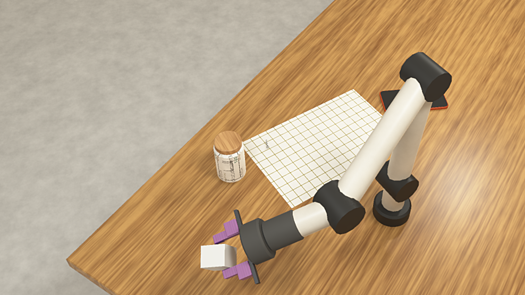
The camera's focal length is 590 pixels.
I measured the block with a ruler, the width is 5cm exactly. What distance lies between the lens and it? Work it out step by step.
True span ≈ 5.0 cm (as stated)
Edges: (218, 244), (218, 270)
Span in the image = 270 - 244 = 26 px
Distance from the camera = focal length × true span / span in the image = 590 × 5.0 / 26 = 113.5 cm
